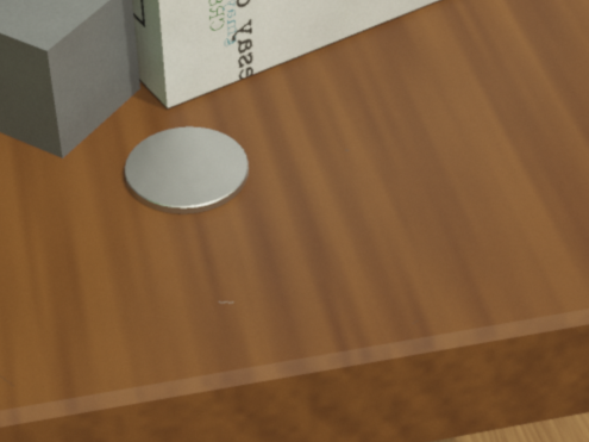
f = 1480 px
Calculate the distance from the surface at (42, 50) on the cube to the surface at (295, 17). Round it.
6 cm
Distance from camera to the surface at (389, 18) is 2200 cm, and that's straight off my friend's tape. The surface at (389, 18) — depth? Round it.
About 34 cm, going by the photo. Is 2200 cm a typo?
